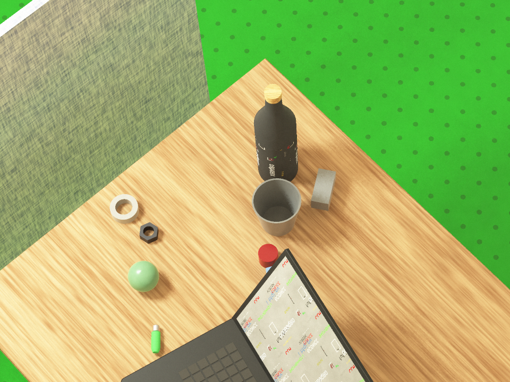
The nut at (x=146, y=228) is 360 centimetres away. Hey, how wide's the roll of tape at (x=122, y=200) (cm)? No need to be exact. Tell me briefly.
6 centimetres
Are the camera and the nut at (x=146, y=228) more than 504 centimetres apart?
no
